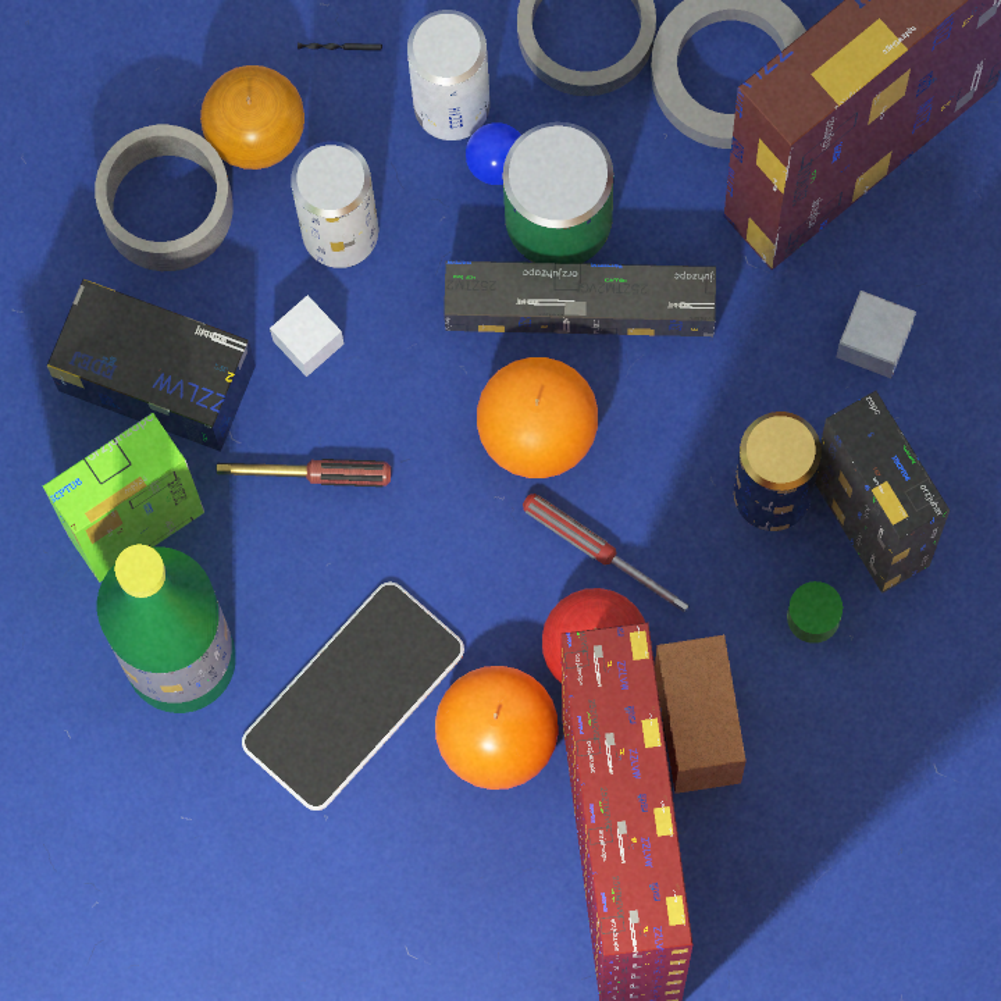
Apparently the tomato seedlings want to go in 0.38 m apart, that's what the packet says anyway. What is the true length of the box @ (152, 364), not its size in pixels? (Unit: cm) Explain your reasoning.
Depth ~ 311.6 cm
Opposite edges: (61, 331), (241, 398)
Apparent size = sqrt((241 - 61)**2 + (398 - 331)**2) = 192 px
Focal length ~ 4620 px
Physical size = depth * apparent size / focal length = 311.6 * 192 / 4620 = 12.9 cm
